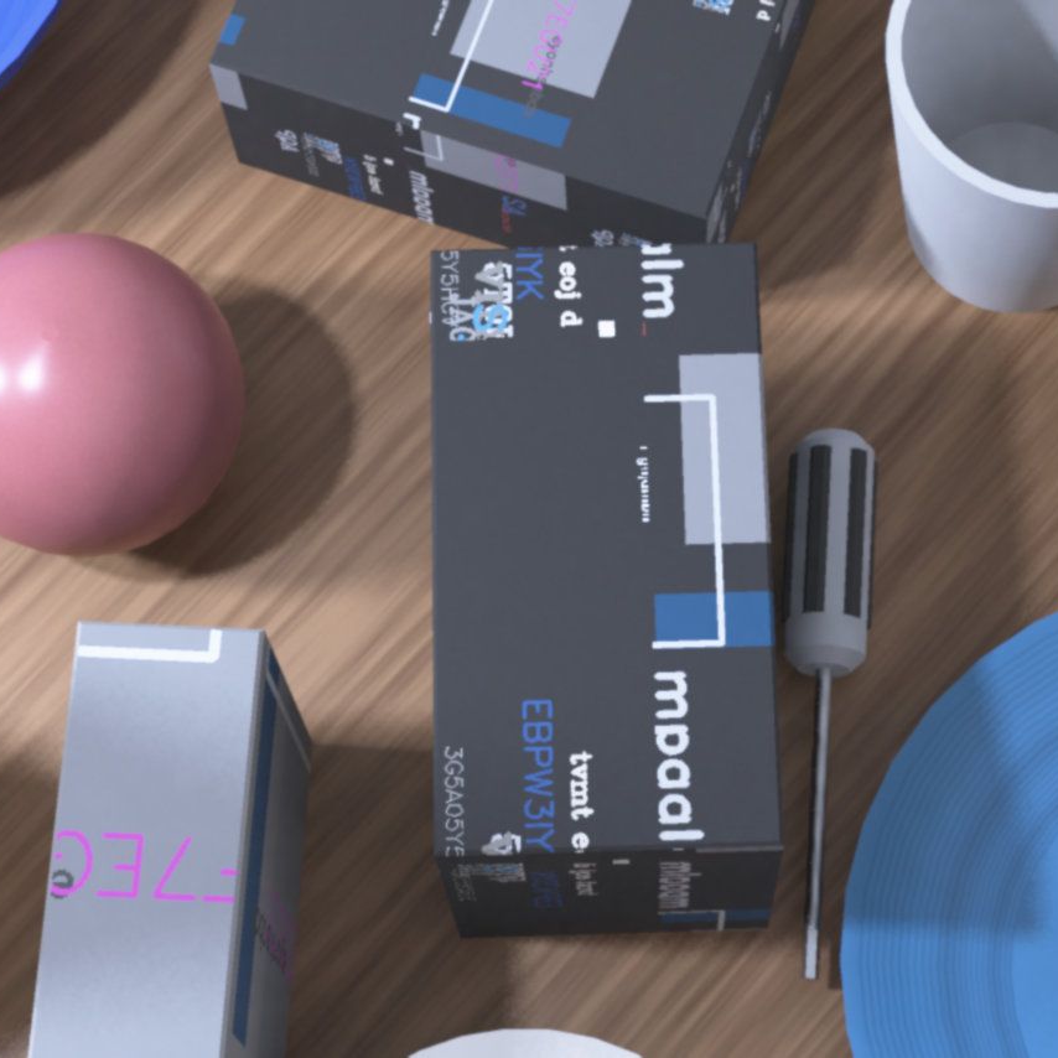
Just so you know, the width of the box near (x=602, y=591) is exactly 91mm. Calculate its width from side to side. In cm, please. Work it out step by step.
Actual size = 9.1 cm, as given
Answer: 9.1 cm
